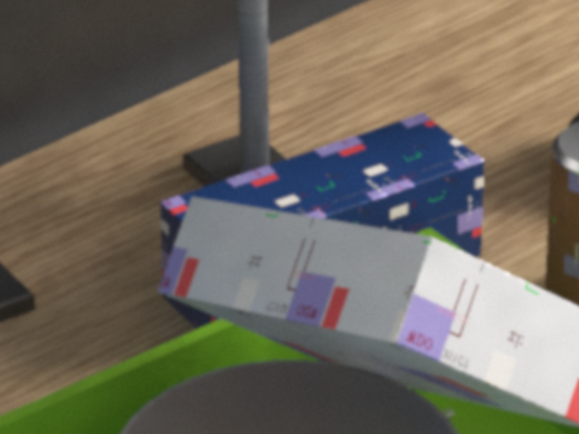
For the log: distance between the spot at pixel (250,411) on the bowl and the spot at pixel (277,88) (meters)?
0.46 metres.
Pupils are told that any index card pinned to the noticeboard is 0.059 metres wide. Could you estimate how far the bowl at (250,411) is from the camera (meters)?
1.8 metres.
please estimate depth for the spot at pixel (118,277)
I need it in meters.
2.01 metres.
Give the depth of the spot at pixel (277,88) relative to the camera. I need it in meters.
2.21 metres.
